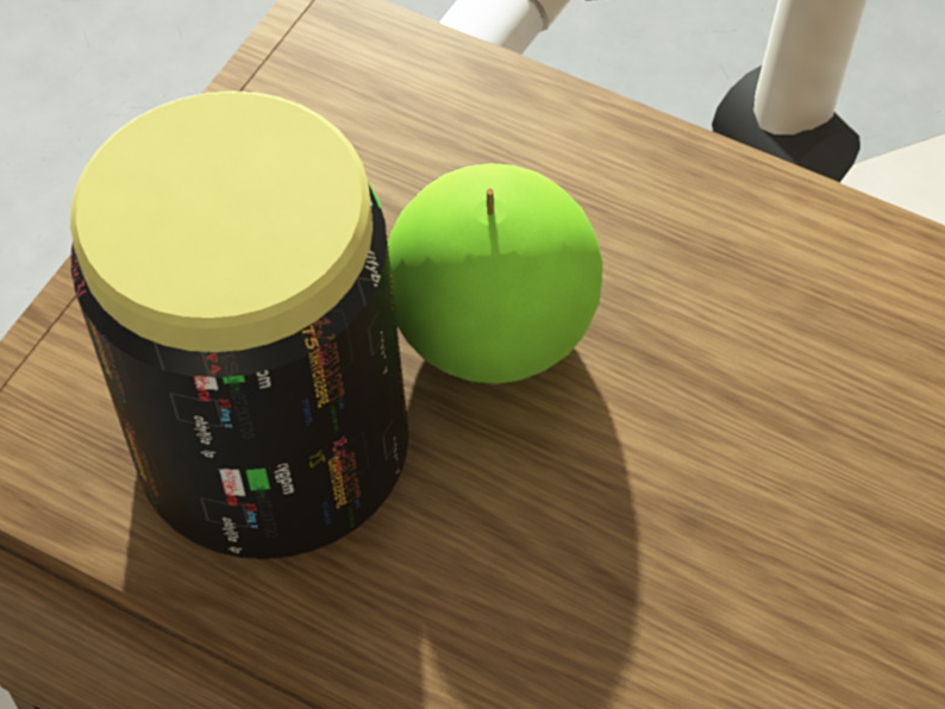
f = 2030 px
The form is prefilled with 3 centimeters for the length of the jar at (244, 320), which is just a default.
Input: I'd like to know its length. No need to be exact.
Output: 15 centimeters.
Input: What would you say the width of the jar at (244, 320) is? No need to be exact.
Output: I'd say 8 centimeters.
